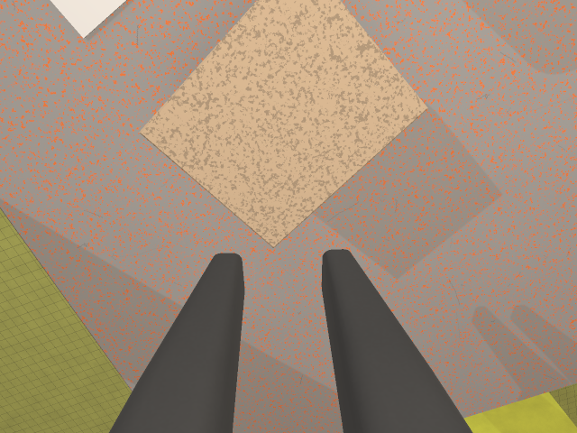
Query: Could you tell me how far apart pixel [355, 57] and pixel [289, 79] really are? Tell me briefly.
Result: ~27 mm
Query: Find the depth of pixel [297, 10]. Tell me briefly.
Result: About 161 mm from the camera.
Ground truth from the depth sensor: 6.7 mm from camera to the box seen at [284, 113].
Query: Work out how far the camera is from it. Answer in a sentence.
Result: I think there's been a mix-up: it looks like 176 mm, not 6.7 mm.
